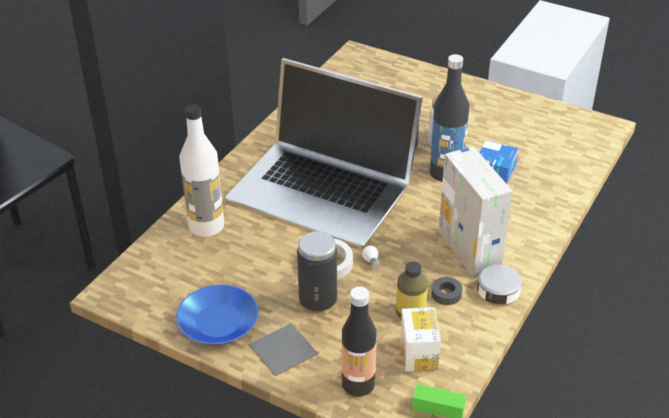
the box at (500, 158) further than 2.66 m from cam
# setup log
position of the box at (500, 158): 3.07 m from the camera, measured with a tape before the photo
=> yes
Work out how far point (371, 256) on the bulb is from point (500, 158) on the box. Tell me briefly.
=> 0.57 m
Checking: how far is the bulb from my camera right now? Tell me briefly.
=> That's 2.78 m.
